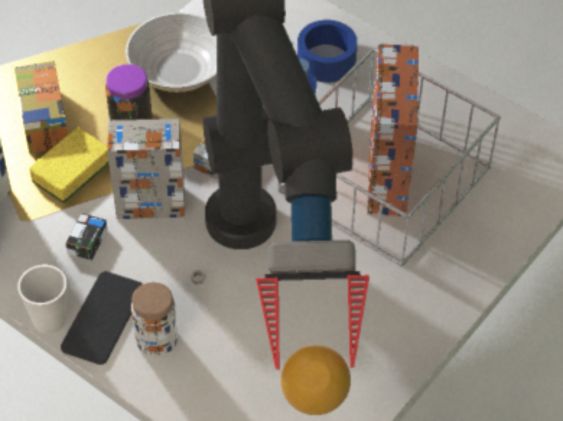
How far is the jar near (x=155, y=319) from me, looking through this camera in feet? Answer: Roughly 6.4 ft.
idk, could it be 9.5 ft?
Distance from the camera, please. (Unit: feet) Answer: Roughly 6.4 ft.
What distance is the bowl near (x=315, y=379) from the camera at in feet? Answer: Roughly 5.6 ft.
